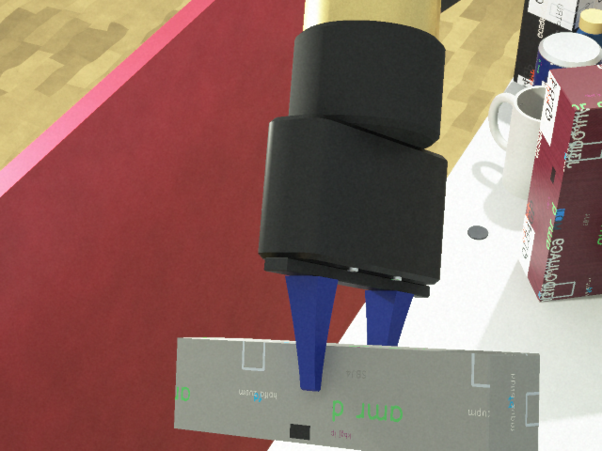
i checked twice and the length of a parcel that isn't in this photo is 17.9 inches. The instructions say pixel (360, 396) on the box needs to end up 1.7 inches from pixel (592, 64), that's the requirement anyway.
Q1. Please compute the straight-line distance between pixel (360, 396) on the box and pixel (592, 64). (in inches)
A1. 31.7

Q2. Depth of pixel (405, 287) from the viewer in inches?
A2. 23.4

